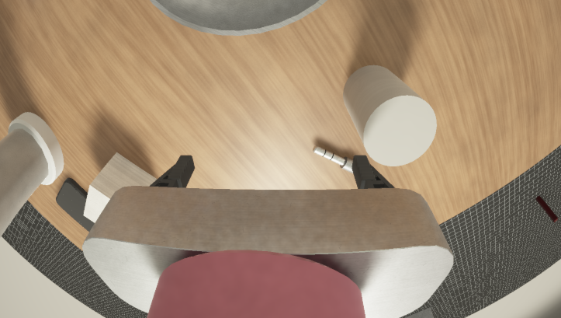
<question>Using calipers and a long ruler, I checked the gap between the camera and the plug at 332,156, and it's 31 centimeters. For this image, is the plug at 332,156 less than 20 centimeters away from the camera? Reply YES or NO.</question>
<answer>NO</answer>
